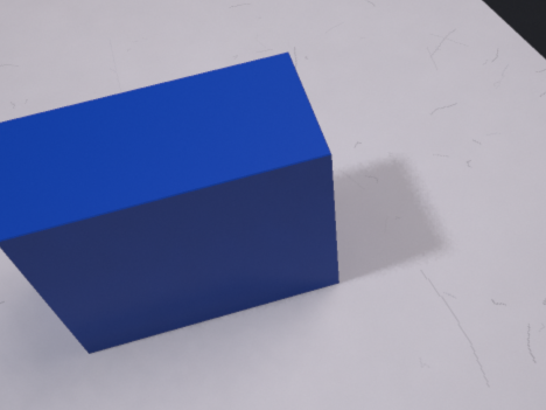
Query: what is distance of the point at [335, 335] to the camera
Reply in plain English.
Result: The depth of the point at [335, 335] is 10.8 in.
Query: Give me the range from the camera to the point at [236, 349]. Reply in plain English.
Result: The distance from the camera to the point at [236, 349] is 10.9 in.
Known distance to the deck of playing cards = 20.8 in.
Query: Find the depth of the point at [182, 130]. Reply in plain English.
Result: In camera coordinates, the point at [182, 130] has a depth of 9.3 in.
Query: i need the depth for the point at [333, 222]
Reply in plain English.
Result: Seen from the camera, the point at [333, 222] lies at a depth of 9.9 in.
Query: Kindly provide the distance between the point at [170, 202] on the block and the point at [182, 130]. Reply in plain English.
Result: A straight line from the point at [170, 202] on the block to the point at [182, 130] would be 1.3 in long.
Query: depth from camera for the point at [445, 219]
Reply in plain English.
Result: Along the camera's viewing axis, the point at [445, 219] is 12.1 in out.
